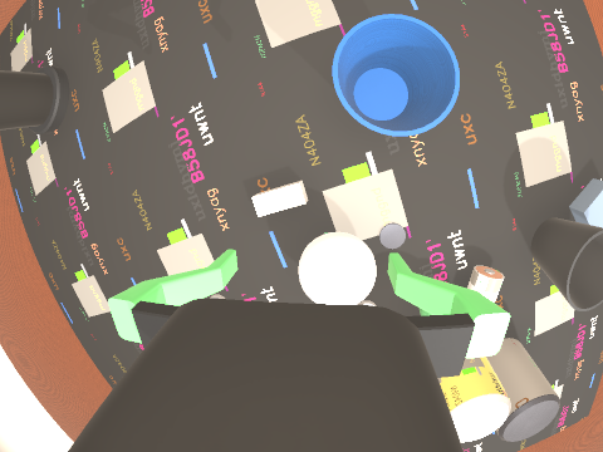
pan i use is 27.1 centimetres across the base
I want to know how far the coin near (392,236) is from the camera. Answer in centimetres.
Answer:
27.5
